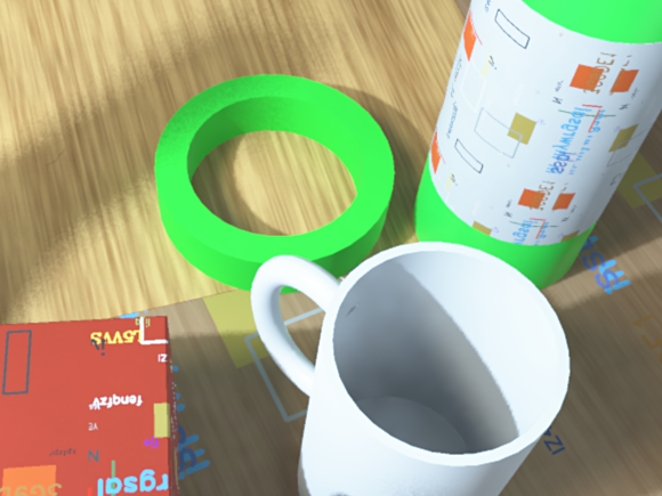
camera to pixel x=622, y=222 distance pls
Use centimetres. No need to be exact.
About 44 cm
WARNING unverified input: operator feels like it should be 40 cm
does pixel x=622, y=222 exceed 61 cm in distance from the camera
No
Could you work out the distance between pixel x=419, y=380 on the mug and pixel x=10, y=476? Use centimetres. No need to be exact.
About 15 cm
